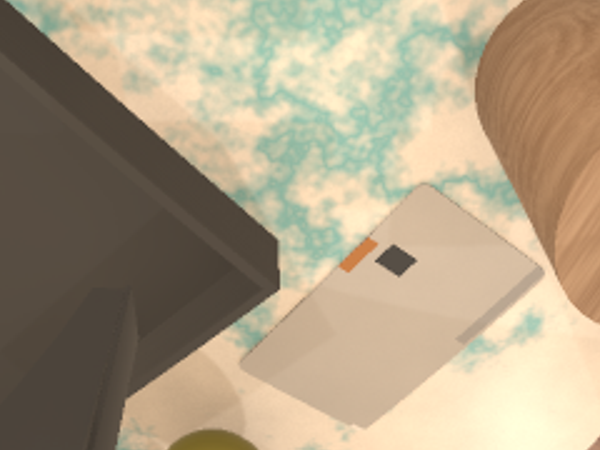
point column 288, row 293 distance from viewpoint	23 cm
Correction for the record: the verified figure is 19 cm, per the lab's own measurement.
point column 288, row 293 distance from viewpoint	19 cm
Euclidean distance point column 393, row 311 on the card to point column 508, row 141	7 cm
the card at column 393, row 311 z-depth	19 cm
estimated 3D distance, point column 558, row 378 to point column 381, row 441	5 cm
